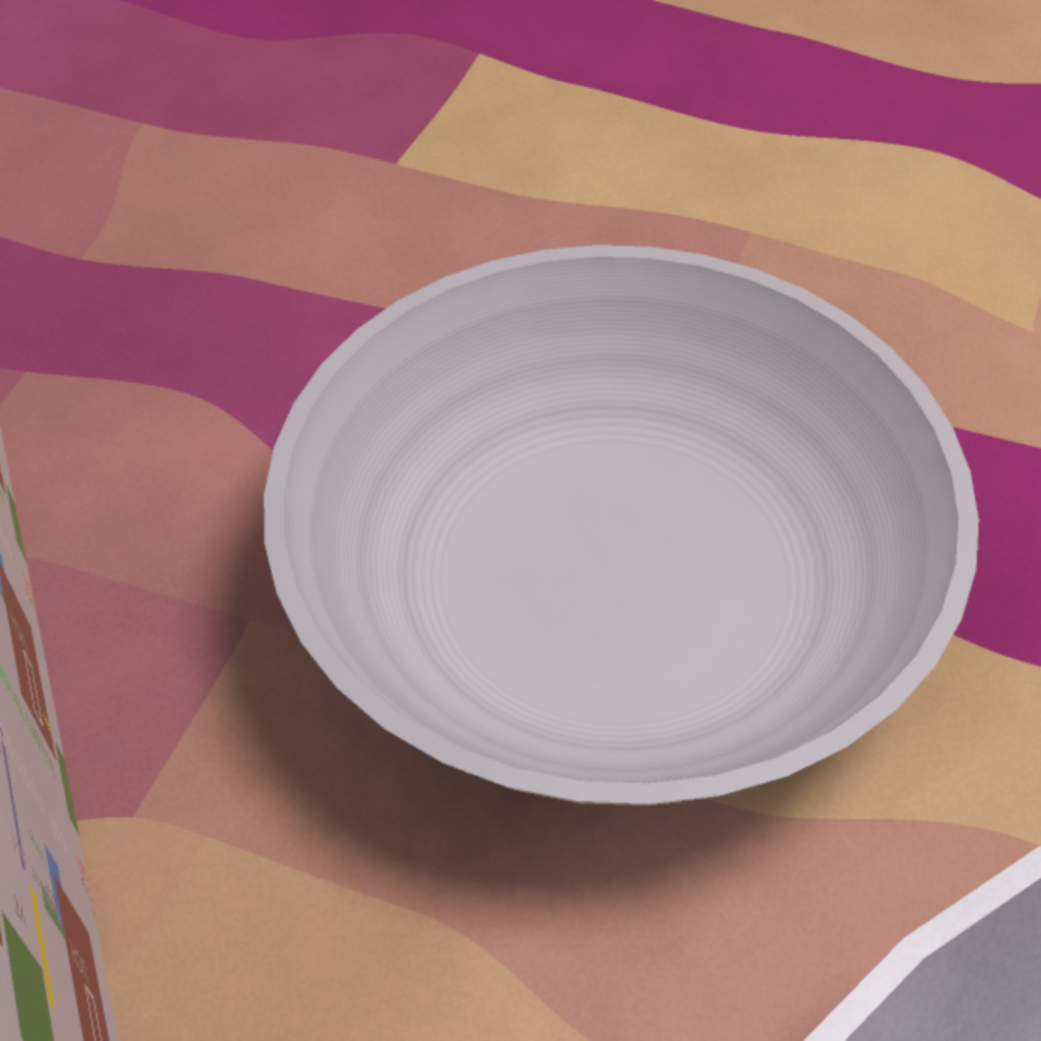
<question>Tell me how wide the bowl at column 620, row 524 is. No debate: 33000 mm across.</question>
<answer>That 33000 mm doesn't fit this picture. I'd estimate 110 mm.</answer>
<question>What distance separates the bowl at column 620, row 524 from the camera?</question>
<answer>Roughly 261 mm</answer>
